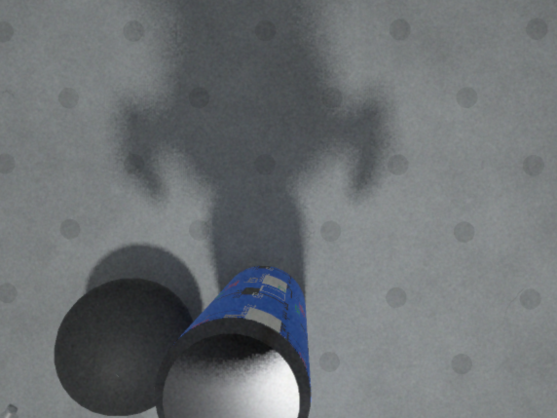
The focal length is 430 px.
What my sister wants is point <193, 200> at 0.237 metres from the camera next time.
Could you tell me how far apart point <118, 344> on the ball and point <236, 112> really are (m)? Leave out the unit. 0.151
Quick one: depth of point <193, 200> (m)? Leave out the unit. 0.276
